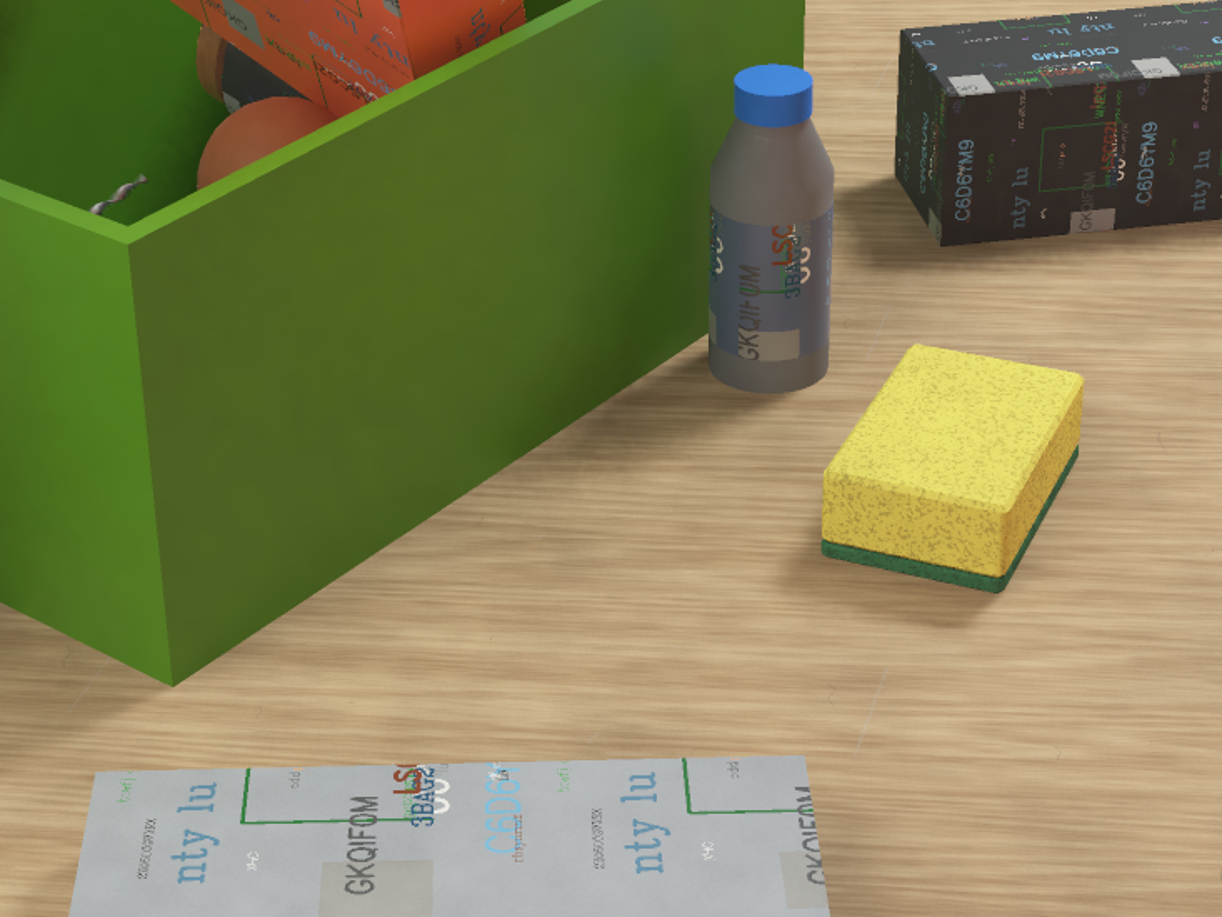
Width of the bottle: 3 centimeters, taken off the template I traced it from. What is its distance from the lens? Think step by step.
Physical size ≈ 3.0 cm (from the question)
Edges: (709, 229), (832, 229)
Size in pixels = 832 - 709 = 123 px
Focal length ≈ 2930 px
Distance = focal length * physical size / size in pixels = 2930 * 3.0 / 123 = 71.5 cm
